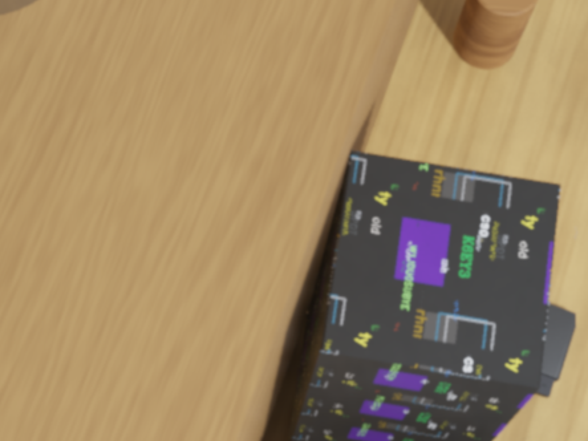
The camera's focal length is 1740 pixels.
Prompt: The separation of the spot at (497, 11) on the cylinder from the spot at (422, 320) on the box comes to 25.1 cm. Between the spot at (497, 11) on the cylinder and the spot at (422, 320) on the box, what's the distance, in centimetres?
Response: The stated value is 25.1 cm.

